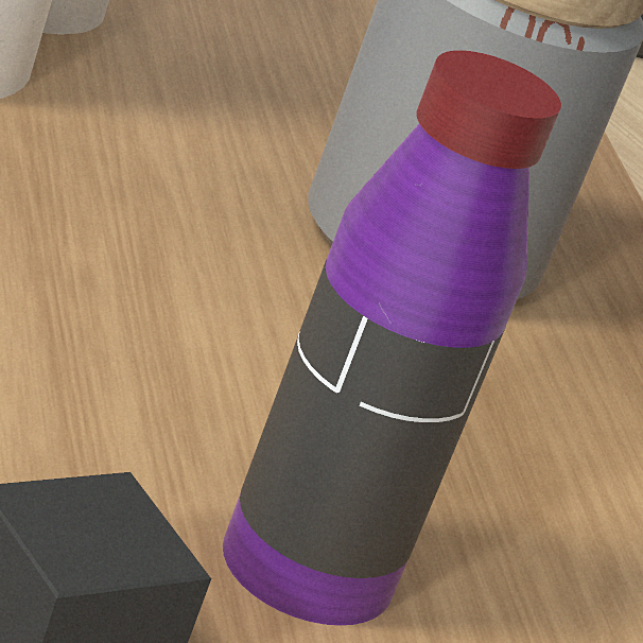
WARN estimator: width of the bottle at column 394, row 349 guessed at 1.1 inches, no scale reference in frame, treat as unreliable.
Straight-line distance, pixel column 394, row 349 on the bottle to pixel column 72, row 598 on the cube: 3.8 inches.
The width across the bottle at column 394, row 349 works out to 1.7 inches.
